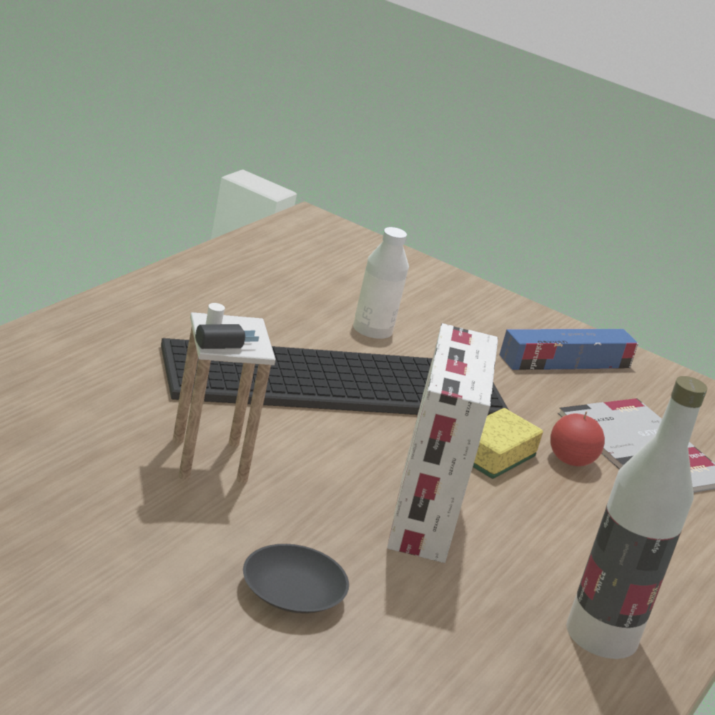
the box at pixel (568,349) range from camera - 6.5 ft.
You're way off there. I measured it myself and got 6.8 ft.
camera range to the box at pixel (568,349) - 6.8 ft.
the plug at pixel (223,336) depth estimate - 5.2 ft.
